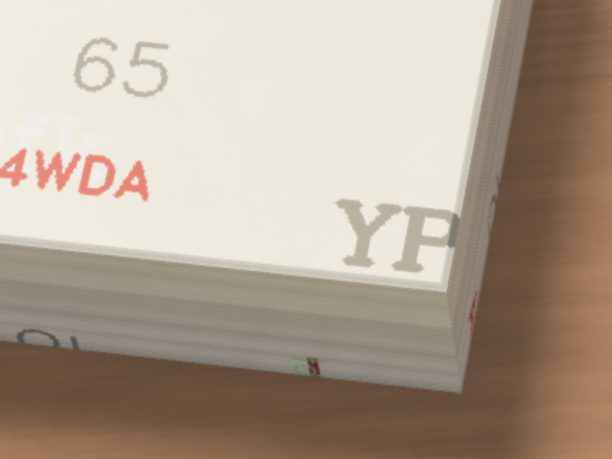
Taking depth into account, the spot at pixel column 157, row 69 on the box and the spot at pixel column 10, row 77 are 1.9 cm apart.
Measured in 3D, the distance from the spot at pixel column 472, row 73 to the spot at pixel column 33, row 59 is 5.6 cm.
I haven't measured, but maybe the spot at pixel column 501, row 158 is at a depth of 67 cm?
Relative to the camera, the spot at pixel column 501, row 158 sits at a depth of 65.4 cm.
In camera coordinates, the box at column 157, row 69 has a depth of 63.6 cm.
